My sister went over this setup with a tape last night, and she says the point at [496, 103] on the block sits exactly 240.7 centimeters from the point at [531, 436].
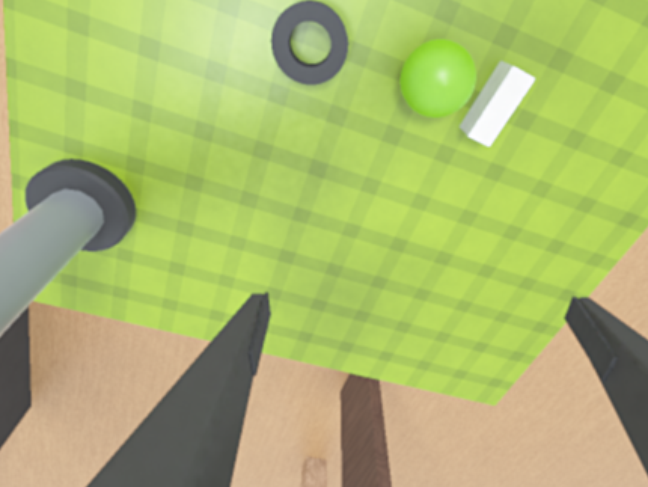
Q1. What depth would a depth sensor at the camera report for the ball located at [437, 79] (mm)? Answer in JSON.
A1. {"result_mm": 275}

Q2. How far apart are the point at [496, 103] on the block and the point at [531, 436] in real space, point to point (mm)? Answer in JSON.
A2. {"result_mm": 2407}

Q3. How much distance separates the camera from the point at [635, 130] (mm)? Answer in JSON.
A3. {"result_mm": 345}

